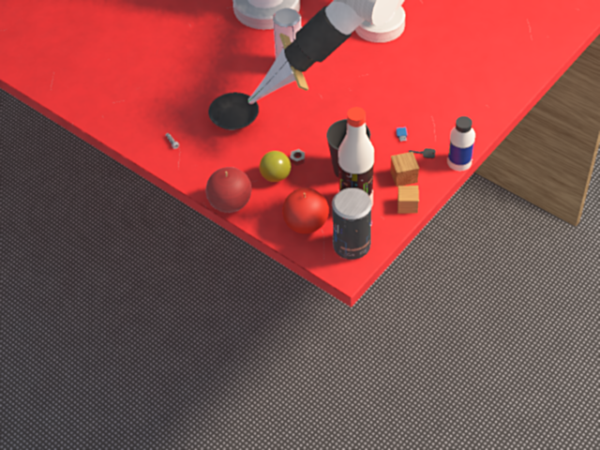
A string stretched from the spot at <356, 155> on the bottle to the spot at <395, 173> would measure 0.16 m.
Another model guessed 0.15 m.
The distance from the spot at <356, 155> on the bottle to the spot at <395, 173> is 0.16 m.
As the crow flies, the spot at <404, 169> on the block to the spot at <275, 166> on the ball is 0.23 m.
